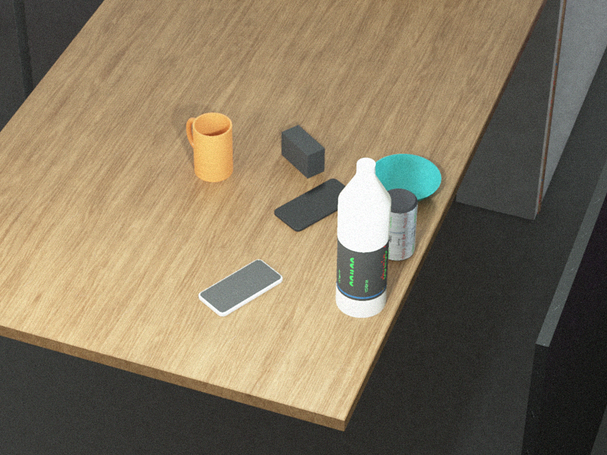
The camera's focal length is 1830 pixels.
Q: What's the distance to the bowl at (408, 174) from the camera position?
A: About 345cm
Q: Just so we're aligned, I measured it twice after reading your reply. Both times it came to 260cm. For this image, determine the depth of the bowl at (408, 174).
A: 260cm
